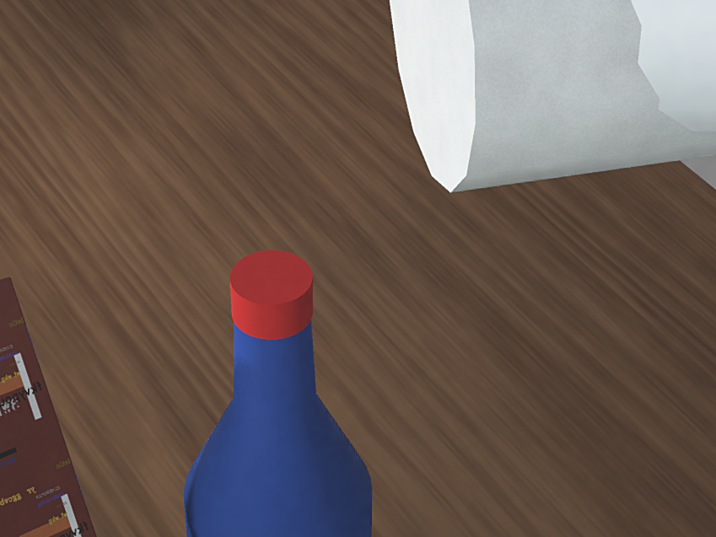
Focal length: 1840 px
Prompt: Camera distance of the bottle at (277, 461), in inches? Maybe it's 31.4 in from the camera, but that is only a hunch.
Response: roughly 27.6 in

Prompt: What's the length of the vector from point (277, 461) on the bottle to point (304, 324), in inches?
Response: roughly 2.5 in

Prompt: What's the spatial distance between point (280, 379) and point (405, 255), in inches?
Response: roughly 18.2 in

